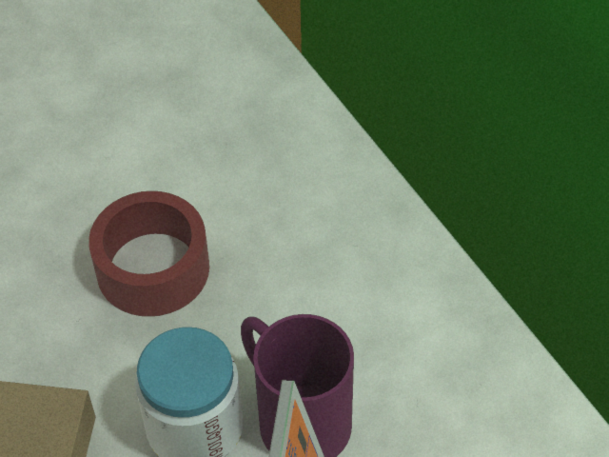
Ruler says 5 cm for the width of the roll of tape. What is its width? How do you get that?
Real size ≈ 5.0 cm (given)
No estimate is needed, so the answer is 5.0 cm.
